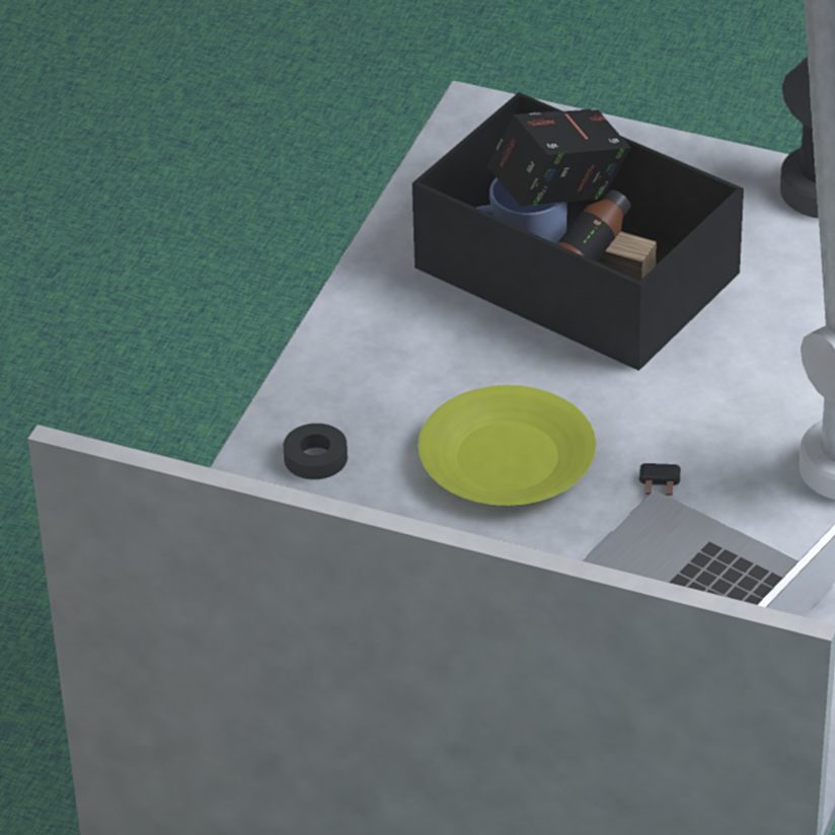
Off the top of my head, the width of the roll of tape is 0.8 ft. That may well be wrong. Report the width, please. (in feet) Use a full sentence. The true width of the roll of tape is 0.2 ft.
